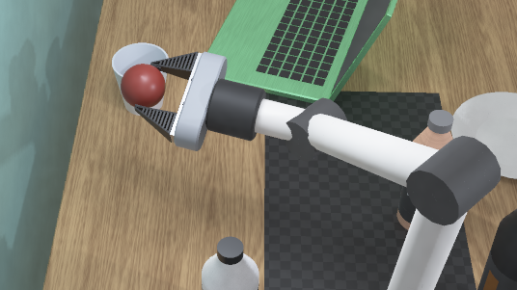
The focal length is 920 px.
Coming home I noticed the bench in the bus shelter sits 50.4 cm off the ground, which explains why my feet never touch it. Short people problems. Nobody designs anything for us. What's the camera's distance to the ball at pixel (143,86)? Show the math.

Real span ≈ 5.5 cm
Edge pixels: (121, 85), (165, 85)
Span in pixels = 165 - 121 = 44 px
Distance = focal length × real span / span in pixels = 920 × 5.5 / 44 = 115.0 cm
